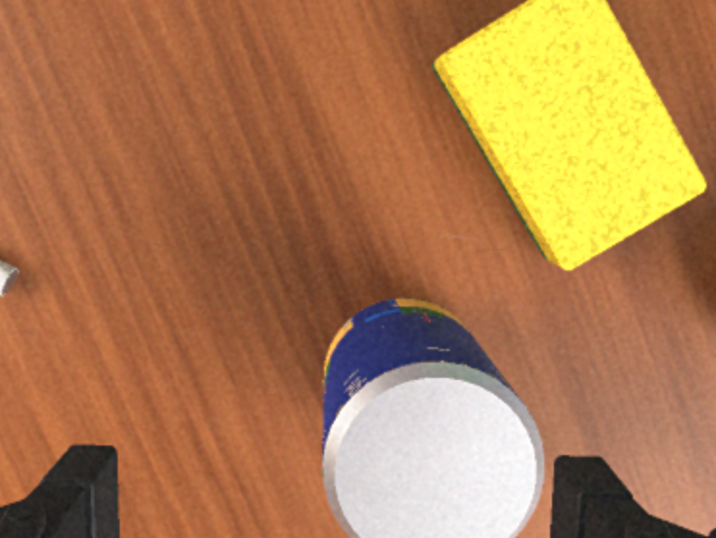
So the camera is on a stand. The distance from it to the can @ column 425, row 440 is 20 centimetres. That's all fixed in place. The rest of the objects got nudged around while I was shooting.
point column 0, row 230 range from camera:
27.4 centimetres
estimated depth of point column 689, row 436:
29.8 centimetres
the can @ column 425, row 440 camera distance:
20 centimetres
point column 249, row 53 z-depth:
26.7 centimetres
